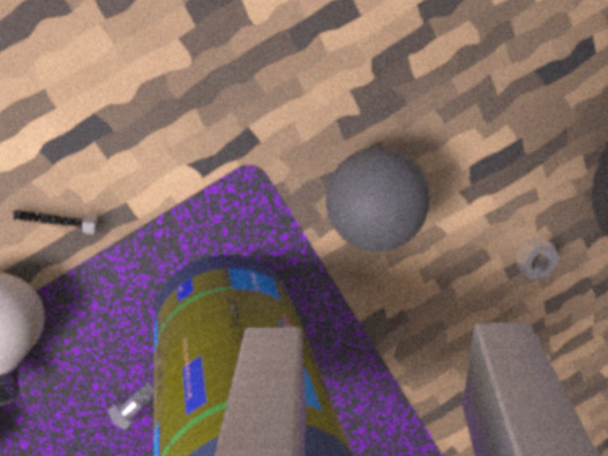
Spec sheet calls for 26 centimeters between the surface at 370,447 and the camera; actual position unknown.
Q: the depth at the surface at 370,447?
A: approximately 36.2 centimeters
